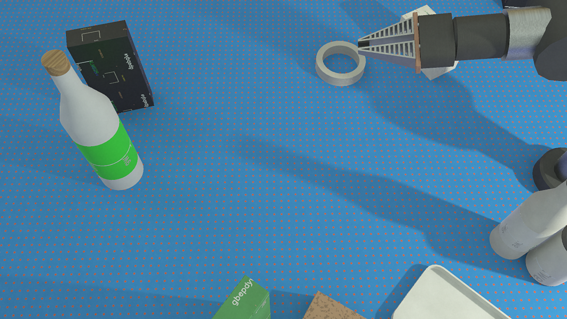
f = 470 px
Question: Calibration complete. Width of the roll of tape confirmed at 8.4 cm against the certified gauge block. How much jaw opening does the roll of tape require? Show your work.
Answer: Actual size ≈ 8.4 cm, as given
No estimate is needed, so the answer is 8.4 cm.
